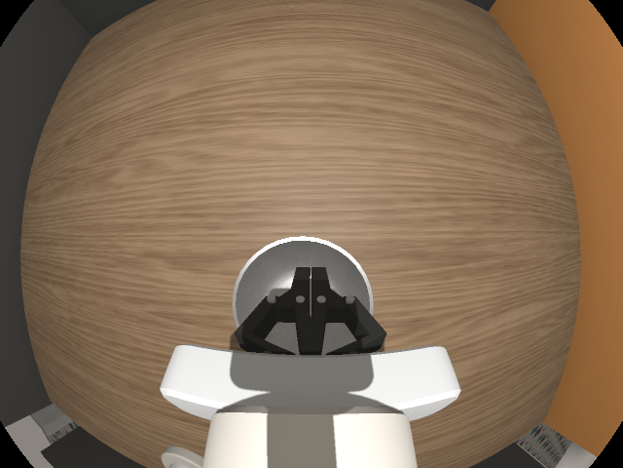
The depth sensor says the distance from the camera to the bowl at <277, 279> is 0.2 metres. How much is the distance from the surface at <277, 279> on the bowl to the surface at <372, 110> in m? 0.205
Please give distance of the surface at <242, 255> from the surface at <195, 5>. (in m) 0.528
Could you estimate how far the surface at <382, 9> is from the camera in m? 0.244
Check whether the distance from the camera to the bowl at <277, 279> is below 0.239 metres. Yes.
